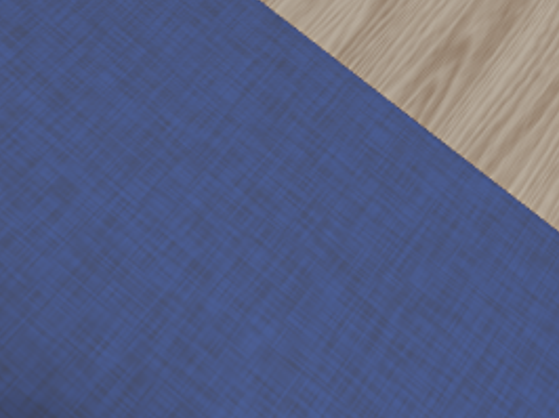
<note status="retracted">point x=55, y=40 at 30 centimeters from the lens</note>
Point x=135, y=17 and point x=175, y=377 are 14 centimeters apart.
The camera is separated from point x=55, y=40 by 40.9 centimeters.
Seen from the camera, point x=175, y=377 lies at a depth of 37.3 centimeters.
